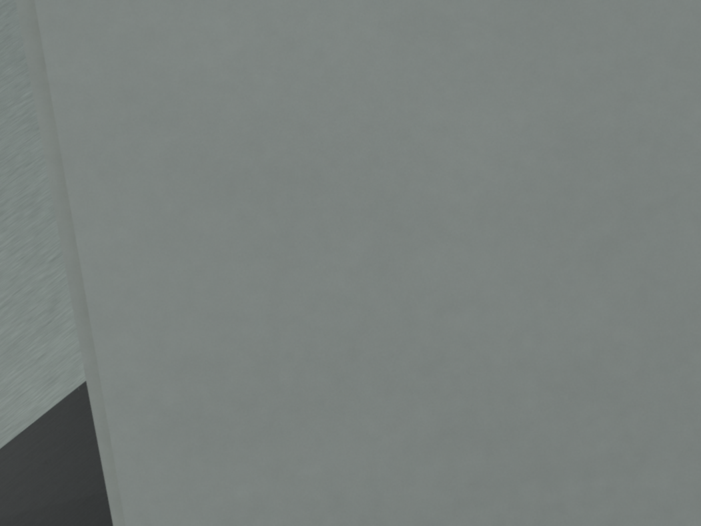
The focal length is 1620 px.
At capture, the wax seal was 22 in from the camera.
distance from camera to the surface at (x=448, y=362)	18.6 in.
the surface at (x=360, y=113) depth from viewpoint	15 in.
